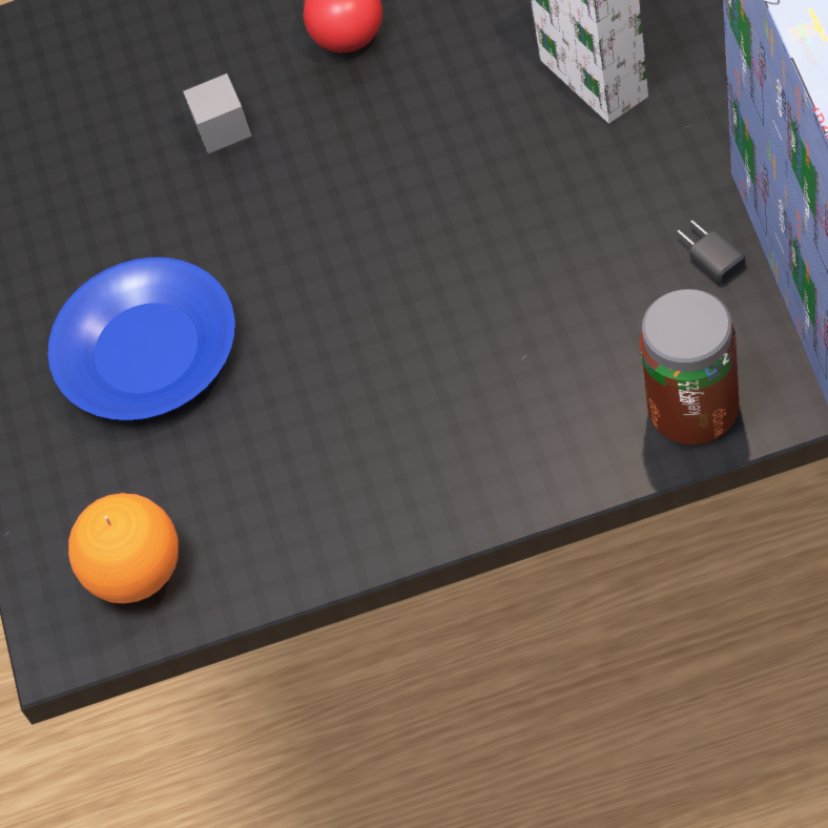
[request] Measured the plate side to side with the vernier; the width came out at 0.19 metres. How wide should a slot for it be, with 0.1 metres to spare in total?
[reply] 0.29 metres
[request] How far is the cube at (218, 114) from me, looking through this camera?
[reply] 2.26 metres
